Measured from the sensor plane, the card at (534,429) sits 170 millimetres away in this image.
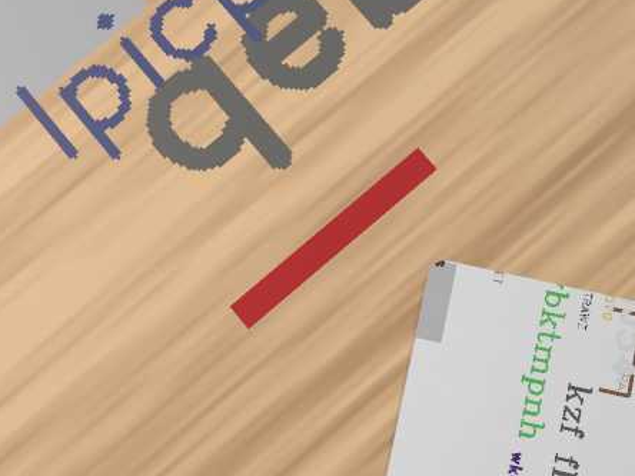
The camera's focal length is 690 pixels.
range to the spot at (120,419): 177 millimetres.
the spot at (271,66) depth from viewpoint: 184 millimetres.
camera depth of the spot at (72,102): 186 millimetres.
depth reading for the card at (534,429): 170 millimetres.
